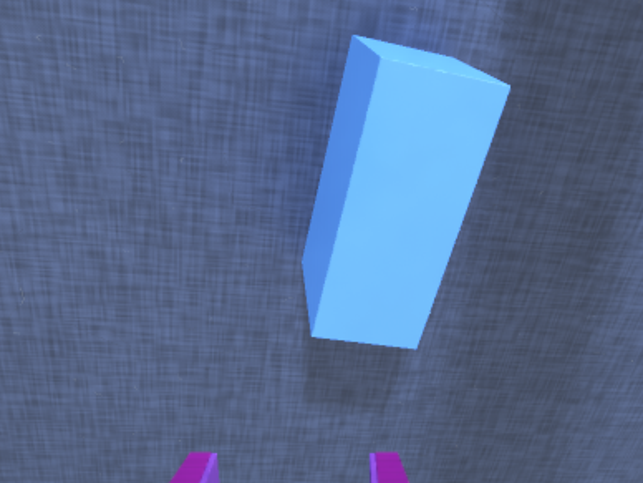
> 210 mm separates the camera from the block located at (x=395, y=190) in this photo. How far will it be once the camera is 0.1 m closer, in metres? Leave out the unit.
0.11
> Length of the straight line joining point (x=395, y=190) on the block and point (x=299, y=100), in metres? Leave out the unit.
0.08
